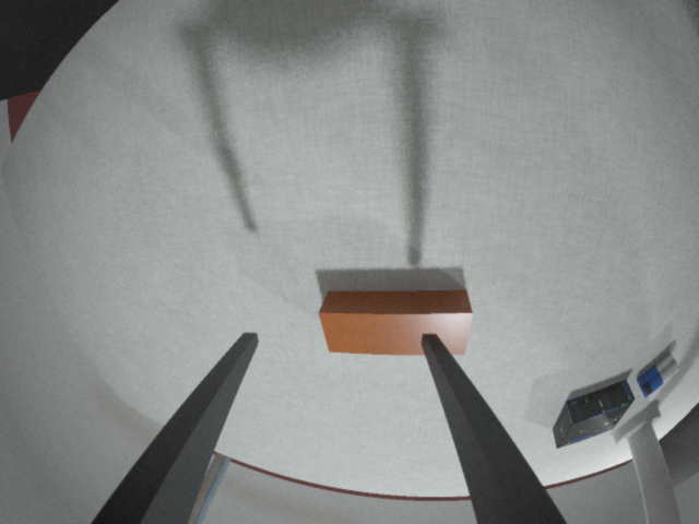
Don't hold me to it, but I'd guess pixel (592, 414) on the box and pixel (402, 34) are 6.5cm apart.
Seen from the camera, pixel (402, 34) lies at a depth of 8.9cm.
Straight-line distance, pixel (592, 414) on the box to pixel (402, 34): 32.7cm.
